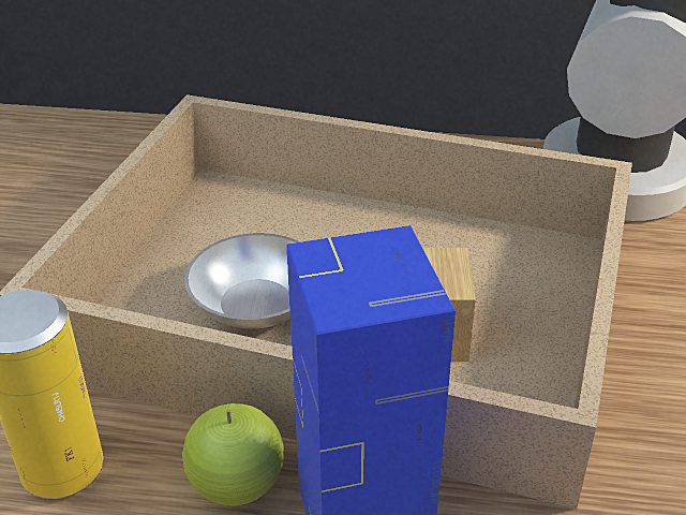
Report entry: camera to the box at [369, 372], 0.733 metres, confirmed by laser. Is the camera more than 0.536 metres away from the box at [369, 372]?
yes
